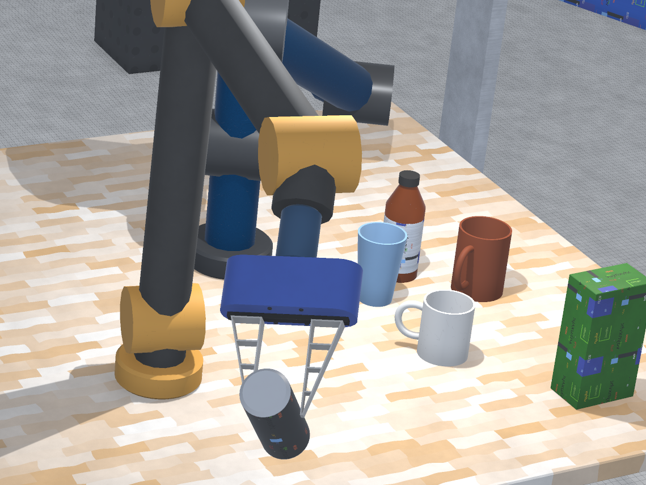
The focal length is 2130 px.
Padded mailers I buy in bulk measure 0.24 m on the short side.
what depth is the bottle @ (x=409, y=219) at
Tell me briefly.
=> It's roughly 3.04 m from the lens.
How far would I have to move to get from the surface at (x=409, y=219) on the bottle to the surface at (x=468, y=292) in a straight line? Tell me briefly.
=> roughly 0.14 m
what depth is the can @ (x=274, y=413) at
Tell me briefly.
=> It's 2.15 m away.
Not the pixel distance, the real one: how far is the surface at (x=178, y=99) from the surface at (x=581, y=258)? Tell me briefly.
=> Looks like 0.91 m.
